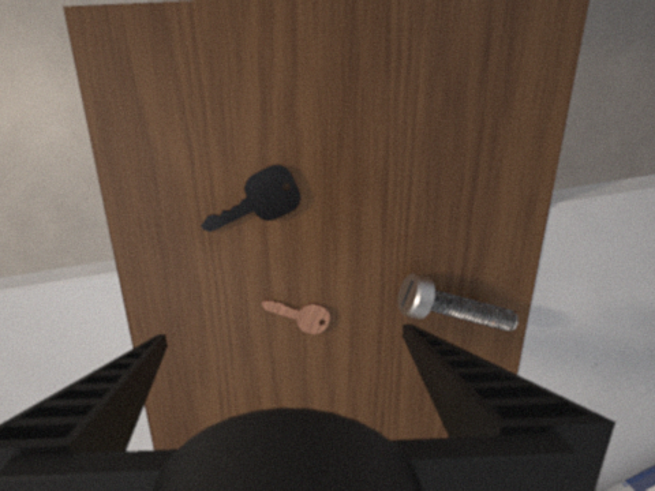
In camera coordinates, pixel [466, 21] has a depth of 6 inches.
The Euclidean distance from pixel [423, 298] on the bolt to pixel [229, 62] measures 6 inches.
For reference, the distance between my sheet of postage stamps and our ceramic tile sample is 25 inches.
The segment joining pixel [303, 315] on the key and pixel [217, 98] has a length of 5 inches.
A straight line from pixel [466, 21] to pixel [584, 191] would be 5 inches long.
